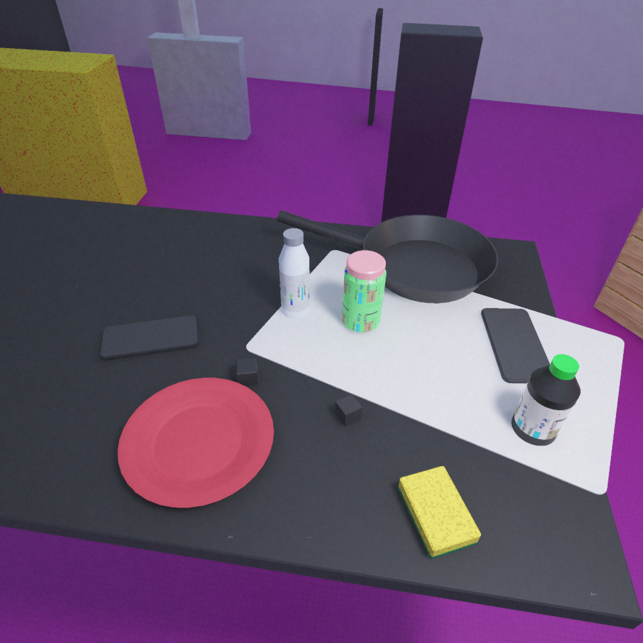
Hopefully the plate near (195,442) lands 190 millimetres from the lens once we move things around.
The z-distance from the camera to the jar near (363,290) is 752 millimetres.
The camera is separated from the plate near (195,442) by 659 millimetres.
